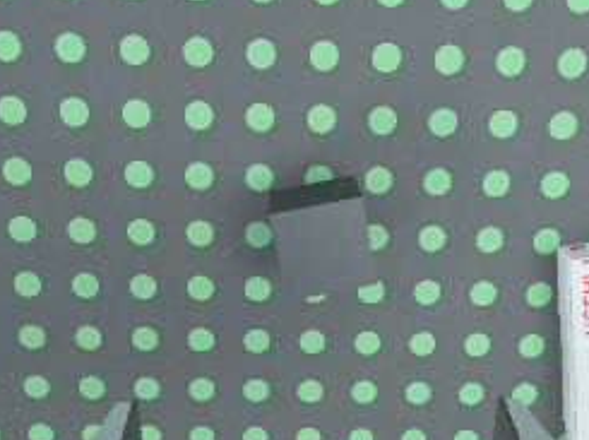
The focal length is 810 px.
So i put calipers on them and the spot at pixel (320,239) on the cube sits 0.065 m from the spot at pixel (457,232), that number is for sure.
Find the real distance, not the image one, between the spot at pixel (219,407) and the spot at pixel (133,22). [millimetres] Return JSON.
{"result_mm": 157}

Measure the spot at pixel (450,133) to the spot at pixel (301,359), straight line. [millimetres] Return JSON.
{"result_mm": 109}

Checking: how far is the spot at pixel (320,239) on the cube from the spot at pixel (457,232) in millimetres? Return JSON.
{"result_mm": 65}

